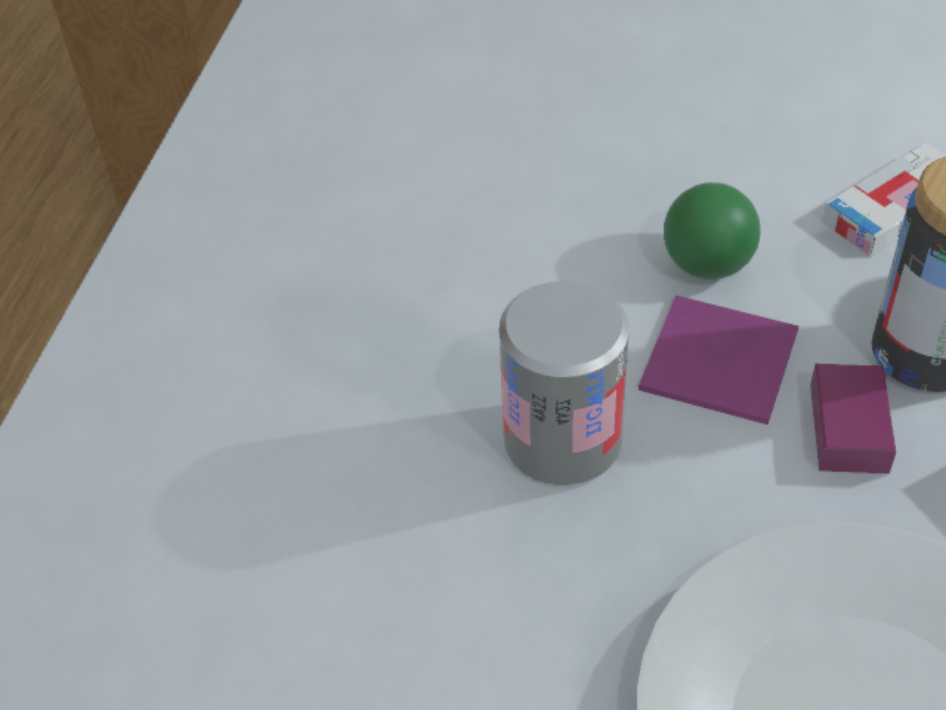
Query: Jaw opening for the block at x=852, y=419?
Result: Roughly 4.7 cm
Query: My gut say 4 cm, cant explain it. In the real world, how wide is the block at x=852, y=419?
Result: Roughly 4.7 cm
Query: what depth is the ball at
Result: Roughly 88.1 cm
